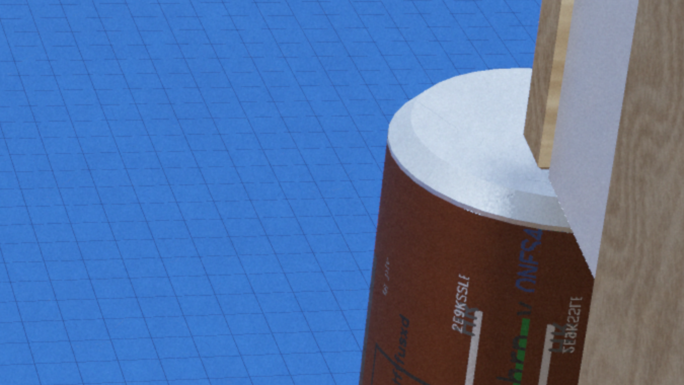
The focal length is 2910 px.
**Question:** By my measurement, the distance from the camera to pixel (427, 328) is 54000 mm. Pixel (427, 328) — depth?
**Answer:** I think there's been a mix-up: it looks like 559 mm, not 54000 mm.

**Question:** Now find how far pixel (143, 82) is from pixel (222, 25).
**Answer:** ~165 mm

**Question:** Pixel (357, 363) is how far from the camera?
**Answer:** I'd estimate 2321 mm.

